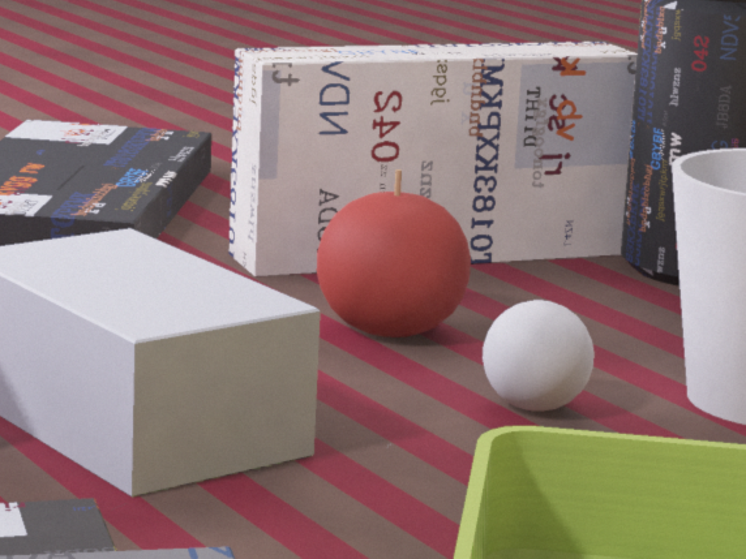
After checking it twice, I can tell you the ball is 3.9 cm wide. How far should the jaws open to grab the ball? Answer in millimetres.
39 mm

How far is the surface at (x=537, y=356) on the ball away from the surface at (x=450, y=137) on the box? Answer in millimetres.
210 mm

